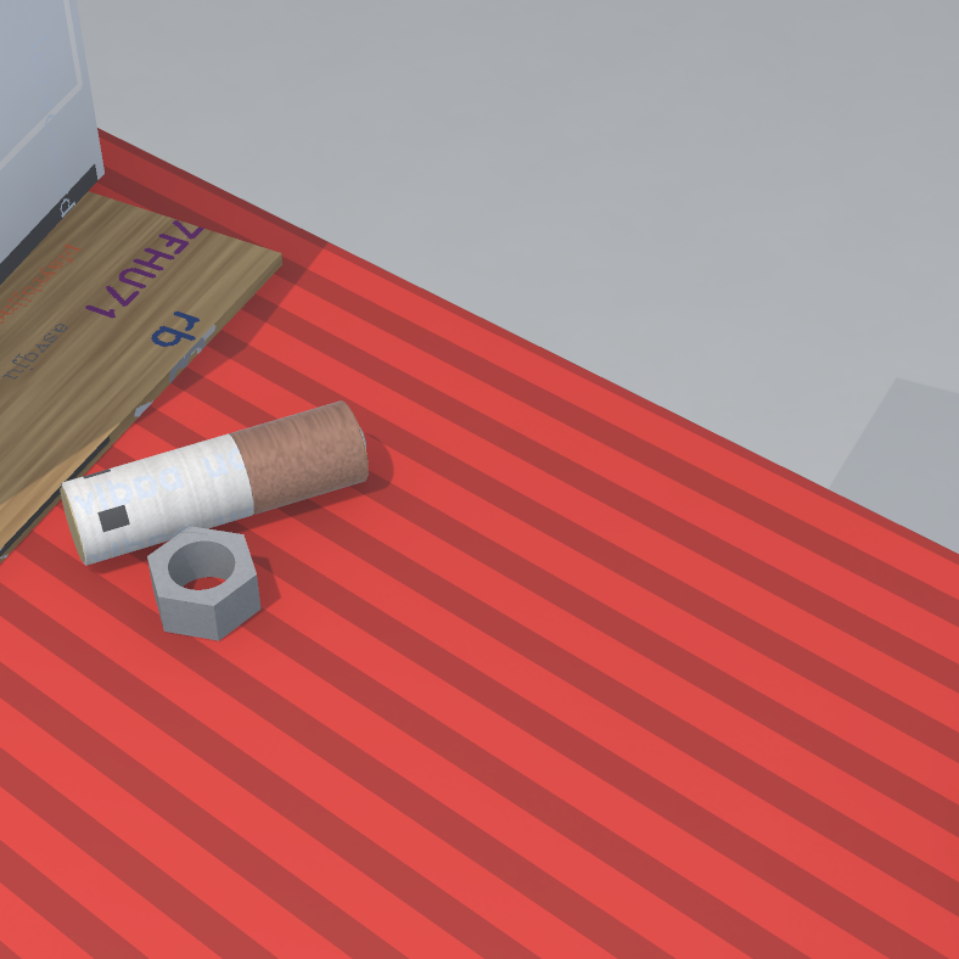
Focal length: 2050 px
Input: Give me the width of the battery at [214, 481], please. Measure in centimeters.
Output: 1.4
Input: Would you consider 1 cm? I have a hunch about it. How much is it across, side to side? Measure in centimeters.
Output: 1.4
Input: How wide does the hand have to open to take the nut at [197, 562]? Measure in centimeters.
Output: 1.6
